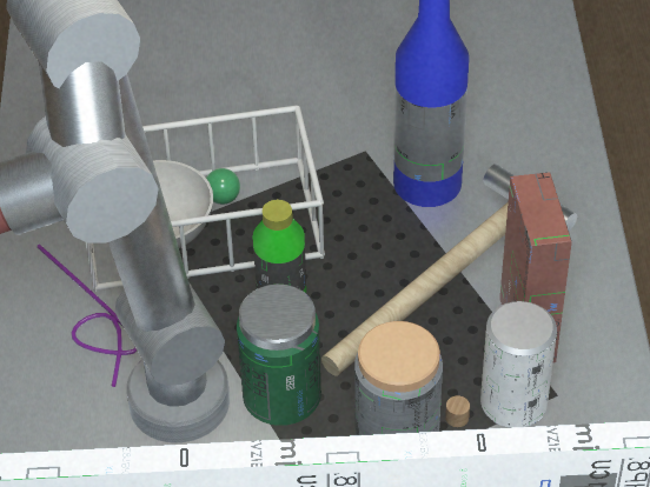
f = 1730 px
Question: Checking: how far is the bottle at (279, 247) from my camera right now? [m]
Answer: 1.73

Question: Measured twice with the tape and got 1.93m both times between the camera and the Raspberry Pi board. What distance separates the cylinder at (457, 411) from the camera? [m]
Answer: 1.68

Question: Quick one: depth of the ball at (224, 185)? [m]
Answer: 1.87

